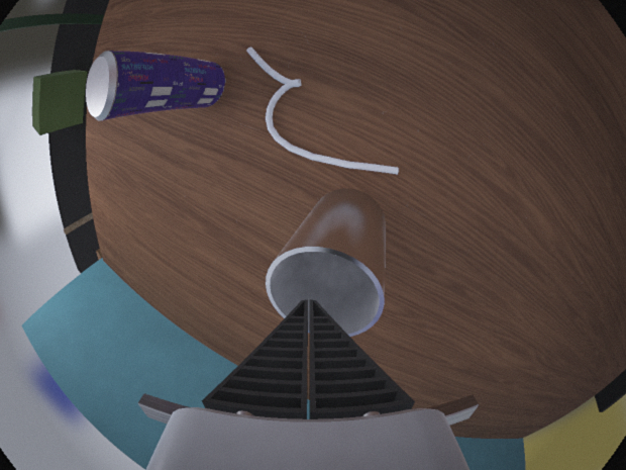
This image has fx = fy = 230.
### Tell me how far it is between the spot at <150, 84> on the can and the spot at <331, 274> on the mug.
8.8in.

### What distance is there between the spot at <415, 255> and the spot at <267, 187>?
6.8in.

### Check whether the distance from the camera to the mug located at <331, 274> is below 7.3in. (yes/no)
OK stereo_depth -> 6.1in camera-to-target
Yes.

